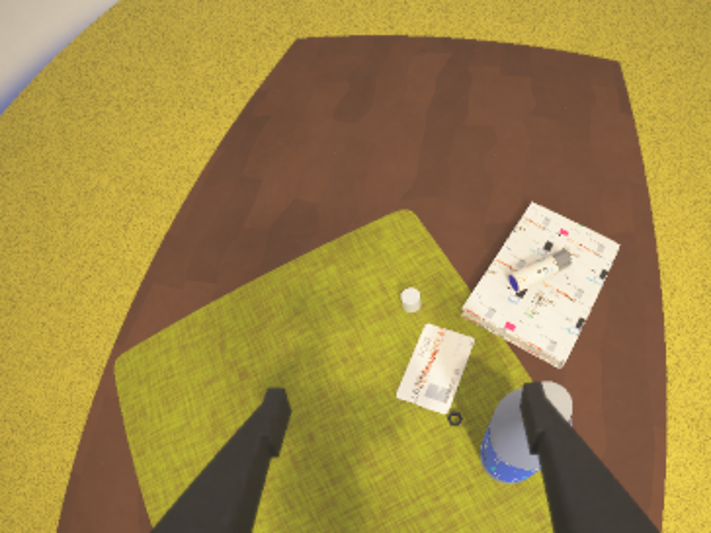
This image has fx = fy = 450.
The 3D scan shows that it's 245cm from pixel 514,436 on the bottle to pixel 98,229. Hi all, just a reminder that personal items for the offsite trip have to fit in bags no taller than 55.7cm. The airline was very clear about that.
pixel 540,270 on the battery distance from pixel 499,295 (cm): 5.9
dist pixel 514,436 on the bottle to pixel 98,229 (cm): 245
